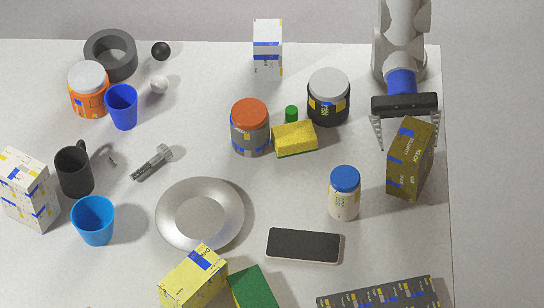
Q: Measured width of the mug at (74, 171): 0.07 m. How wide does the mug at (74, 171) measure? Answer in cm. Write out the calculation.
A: Actual size ≈ 7.0 cm (from the question)
Answer: 7.0 cm
